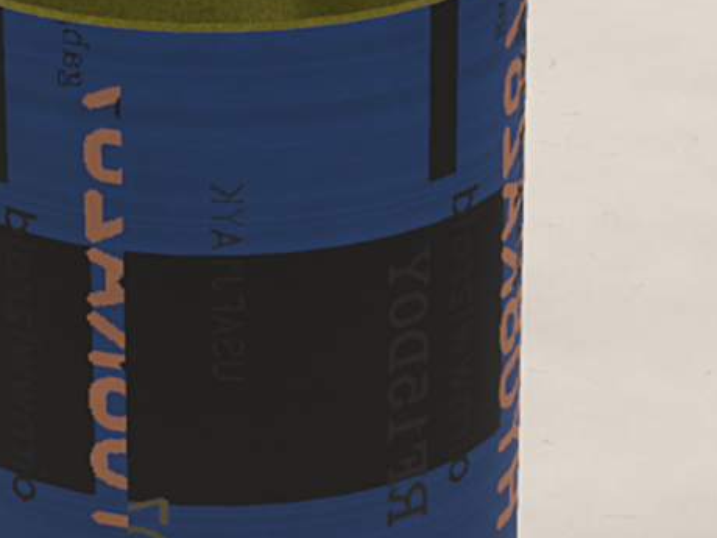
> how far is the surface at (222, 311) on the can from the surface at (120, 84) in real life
Around 0.029 m
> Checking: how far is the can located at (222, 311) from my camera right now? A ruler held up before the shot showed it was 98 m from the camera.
It looks closer to 0.522 m, so I'd double-check that 98 m.
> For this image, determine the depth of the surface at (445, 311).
Around 0.534 m
